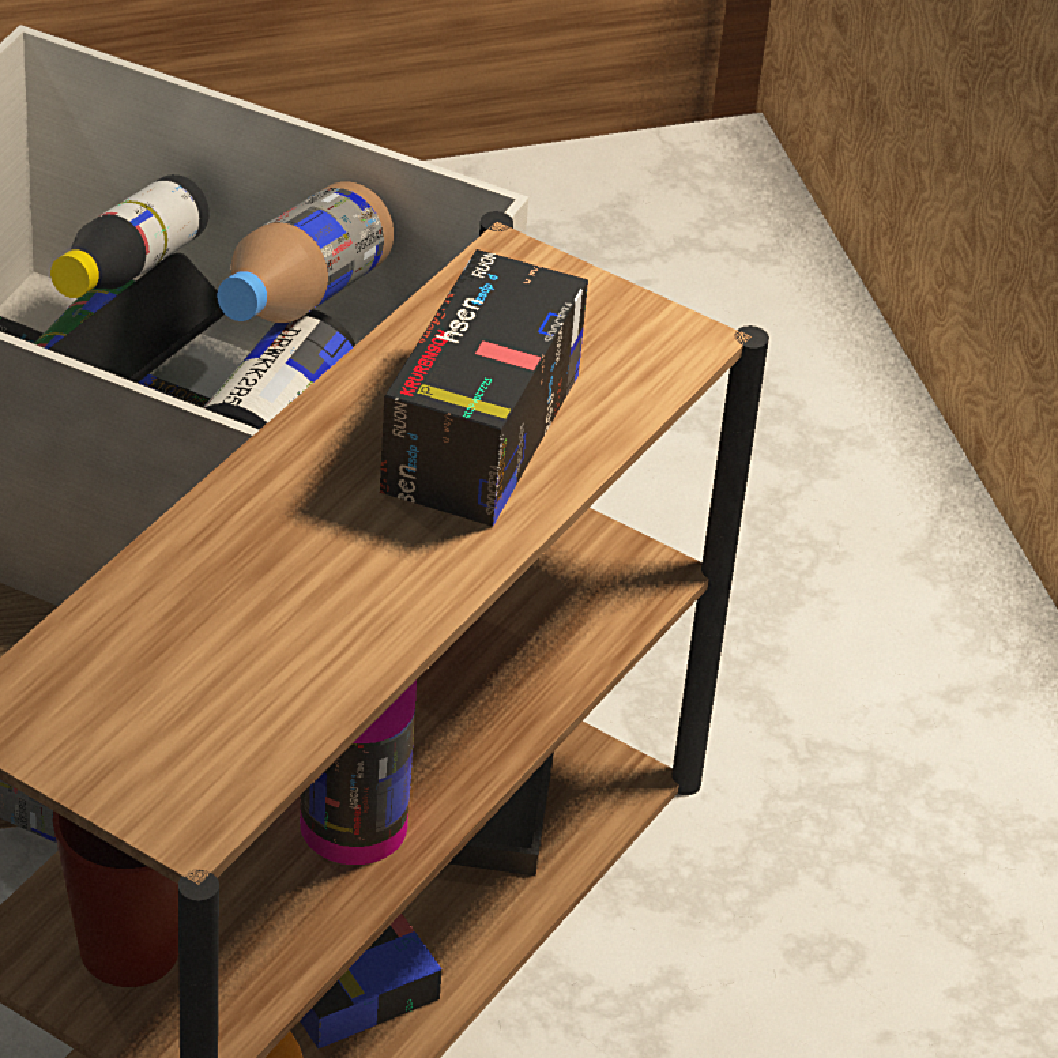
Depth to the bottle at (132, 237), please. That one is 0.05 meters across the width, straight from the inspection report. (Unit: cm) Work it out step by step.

Physical span = 5.0 cm, as given
Endpoints: (110, 210), (147, 269)
Span in the image = √((147 - 110)² + (269 - 210)²) = 70 px
Focal length ≈ 3340 px
Distance = focal length · physical span / span in the image = 3340 · 5.0 / 70 = 238.6 cm
